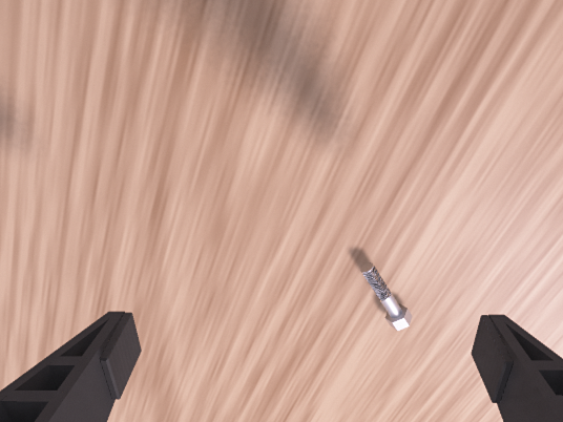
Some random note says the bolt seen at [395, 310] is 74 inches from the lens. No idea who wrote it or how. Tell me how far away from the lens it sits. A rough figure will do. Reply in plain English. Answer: The depth of the bolt seen at [395, 310] is 7 inches.
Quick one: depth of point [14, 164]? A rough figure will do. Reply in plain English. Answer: Seen from the camera, point [14, 164] lies at a depth of 7 inches.
